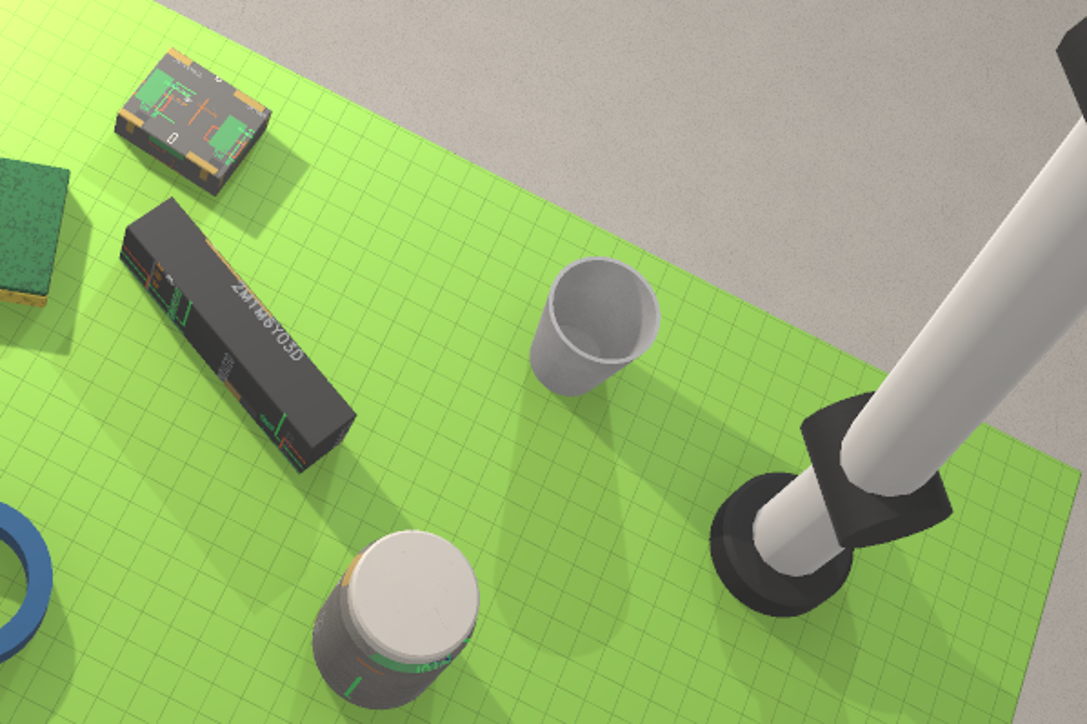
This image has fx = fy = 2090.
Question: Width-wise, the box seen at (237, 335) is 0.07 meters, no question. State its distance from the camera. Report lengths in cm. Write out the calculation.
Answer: Real span ≈ 7.0 cm, as given
Opposite edges: (203, 359), (266, 307)
Apparent span = √((266 - 203)² + (359 - 307)²) = 82 px
Distance = focal length · real span / apparent span = 2090 · 7.0 / 82 = 178.4 cm
